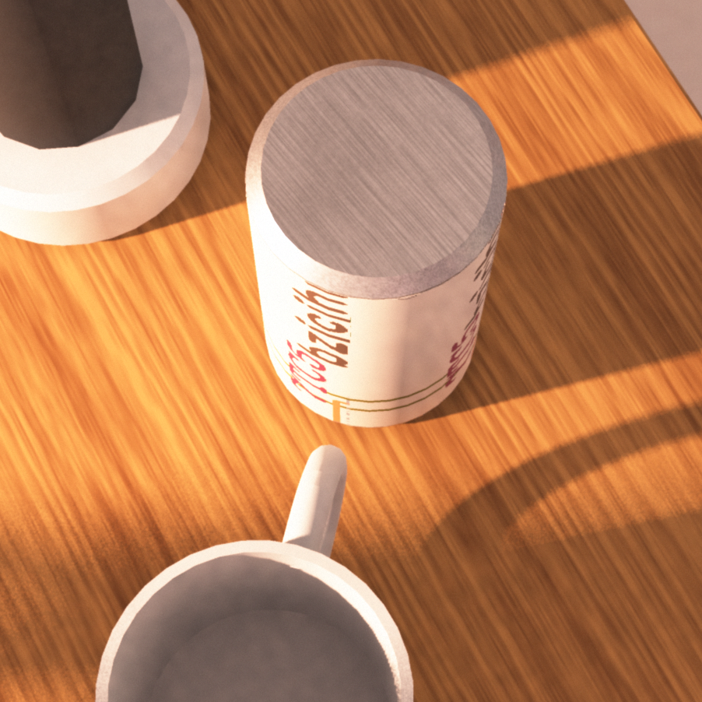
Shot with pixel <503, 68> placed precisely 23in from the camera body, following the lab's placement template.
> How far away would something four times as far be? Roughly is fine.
92in
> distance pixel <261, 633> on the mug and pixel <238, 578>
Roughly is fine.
2in
